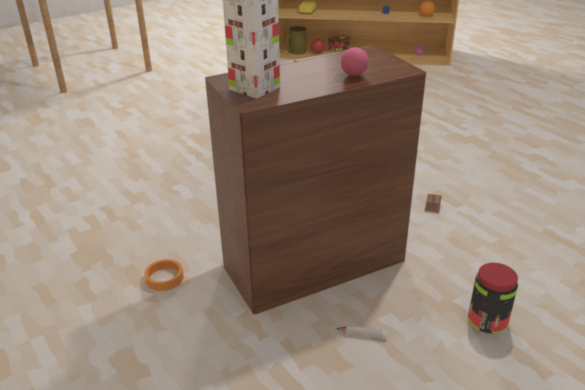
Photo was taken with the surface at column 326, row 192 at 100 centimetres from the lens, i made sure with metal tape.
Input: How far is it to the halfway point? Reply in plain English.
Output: Going by the figure you gave, it's 50 centimetres.
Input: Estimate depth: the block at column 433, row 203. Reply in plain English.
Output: Depth: 131.6 centimetres.
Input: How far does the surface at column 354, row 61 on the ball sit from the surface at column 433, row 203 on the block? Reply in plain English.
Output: Straight line: 49.4 centimetres.
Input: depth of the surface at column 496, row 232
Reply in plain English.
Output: The depth is 126.2 centimetres.
